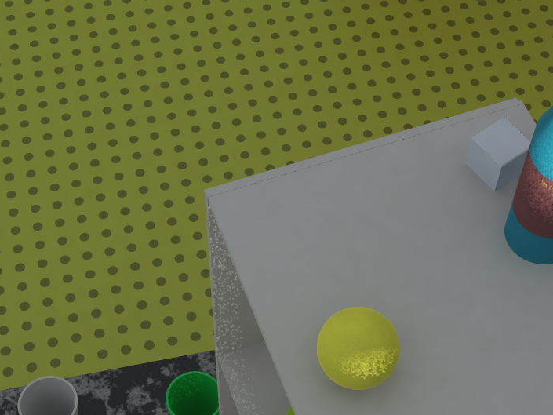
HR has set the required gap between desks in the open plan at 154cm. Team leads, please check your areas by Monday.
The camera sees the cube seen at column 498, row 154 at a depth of 102cm.
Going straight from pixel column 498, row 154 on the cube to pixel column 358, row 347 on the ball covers 23cm.
